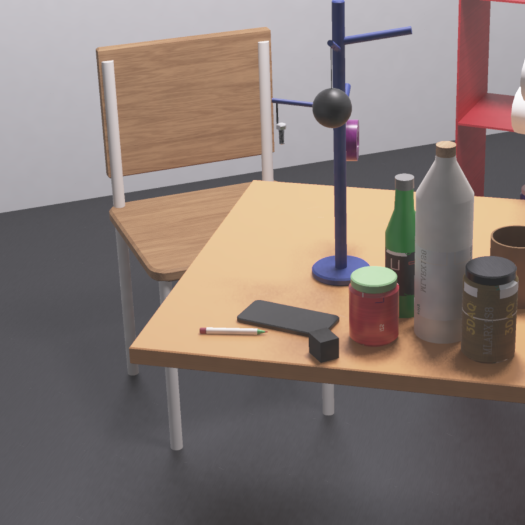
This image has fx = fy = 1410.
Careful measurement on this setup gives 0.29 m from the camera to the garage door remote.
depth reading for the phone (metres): 2.24
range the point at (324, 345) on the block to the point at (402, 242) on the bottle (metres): 0.21
